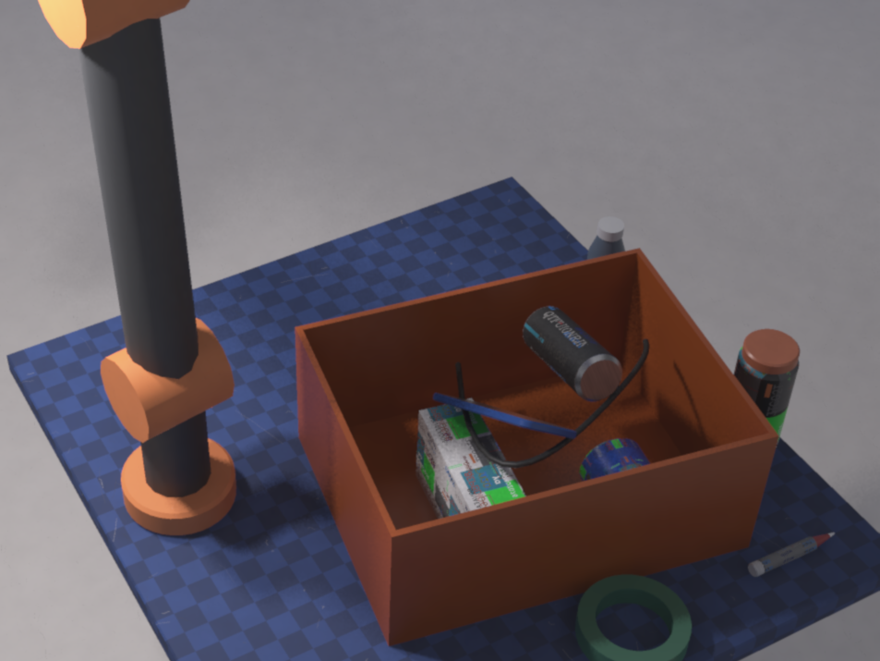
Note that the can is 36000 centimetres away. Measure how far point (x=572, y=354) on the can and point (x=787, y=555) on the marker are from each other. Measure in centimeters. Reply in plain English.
The distance is about 30 centimetres.
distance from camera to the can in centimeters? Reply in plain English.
It looks closer to 160 centimetres, so I'd double-check that 36000 centimetres.
